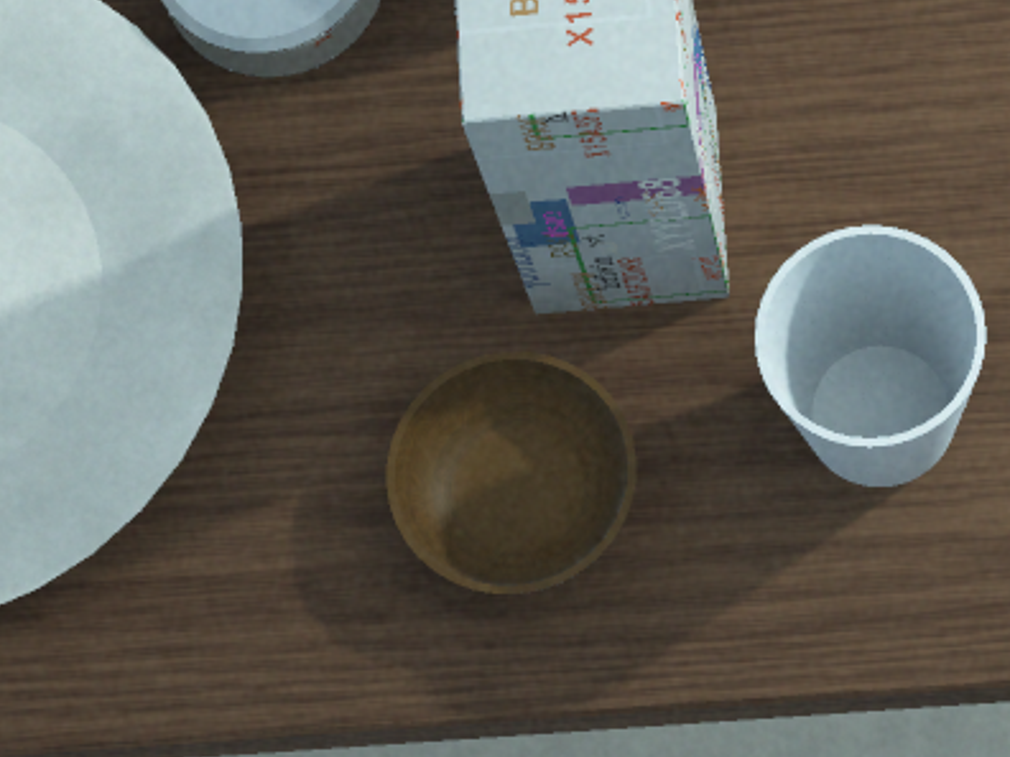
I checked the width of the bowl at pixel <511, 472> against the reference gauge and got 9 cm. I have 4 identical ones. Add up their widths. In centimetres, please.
36
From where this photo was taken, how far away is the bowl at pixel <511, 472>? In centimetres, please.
157
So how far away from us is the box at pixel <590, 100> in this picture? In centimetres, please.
139
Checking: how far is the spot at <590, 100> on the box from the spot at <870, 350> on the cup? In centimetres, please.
23
